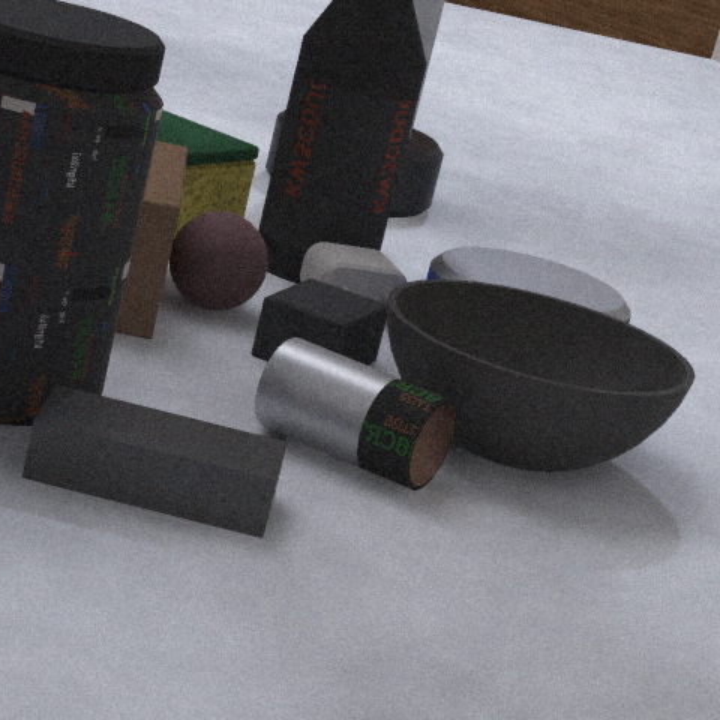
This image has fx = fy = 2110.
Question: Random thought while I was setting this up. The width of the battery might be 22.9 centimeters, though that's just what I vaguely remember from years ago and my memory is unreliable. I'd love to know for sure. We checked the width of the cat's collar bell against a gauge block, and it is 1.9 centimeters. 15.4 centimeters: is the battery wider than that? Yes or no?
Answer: No

